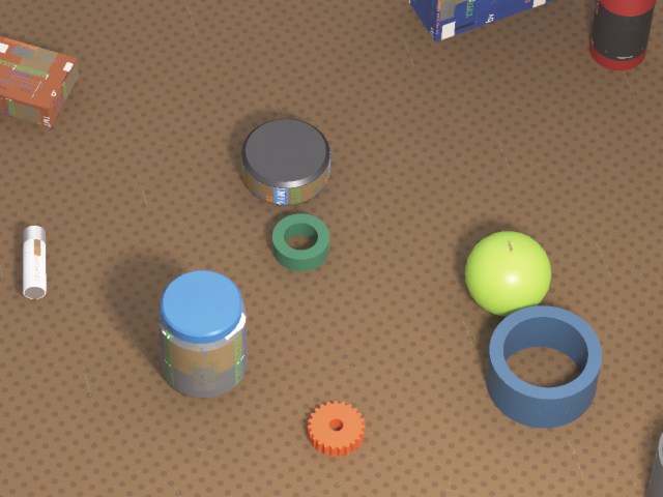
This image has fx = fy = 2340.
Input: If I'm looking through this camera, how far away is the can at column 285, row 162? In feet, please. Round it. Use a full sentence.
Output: The can at column 285, row 162 has a depth from the camera of 7 feet.
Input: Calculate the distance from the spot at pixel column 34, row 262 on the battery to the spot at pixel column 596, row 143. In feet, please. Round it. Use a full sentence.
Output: The distance from the spot at pixel column 34, row 262 on the battery to the spot at pixel column 596, row 143 is 2 feet.
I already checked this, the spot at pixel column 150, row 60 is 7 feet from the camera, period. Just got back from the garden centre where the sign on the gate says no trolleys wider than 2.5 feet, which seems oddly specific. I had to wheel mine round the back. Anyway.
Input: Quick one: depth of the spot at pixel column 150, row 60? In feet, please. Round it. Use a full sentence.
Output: The range from the camera to the spot at pixel column 150, row 60 is 7 feet.
